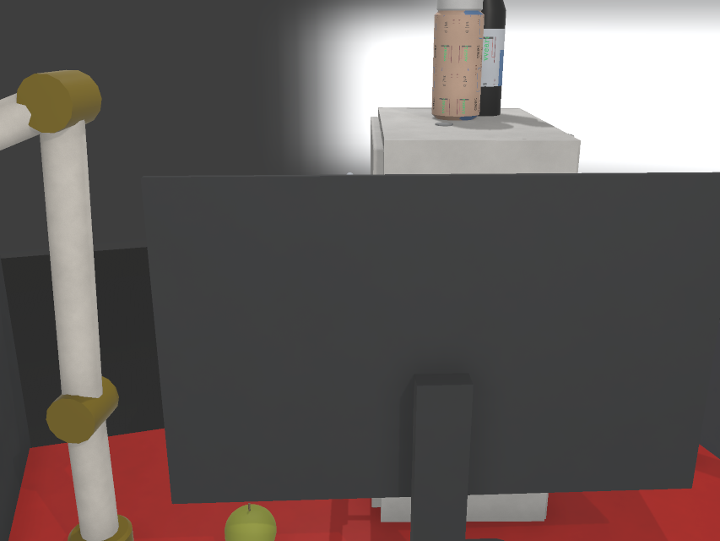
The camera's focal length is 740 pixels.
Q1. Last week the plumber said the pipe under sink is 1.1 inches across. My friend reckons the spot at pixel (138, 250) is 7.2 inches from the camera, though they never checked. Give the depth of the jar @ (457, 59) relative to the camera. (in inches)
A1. 37.1

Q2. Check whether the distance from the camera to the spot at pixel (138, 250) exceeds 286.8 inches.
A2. no

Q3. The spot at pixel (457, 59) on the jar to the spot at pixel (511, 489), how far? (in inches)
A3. 20.8

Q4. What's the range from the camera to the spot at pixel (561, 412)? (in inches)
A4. 29.9

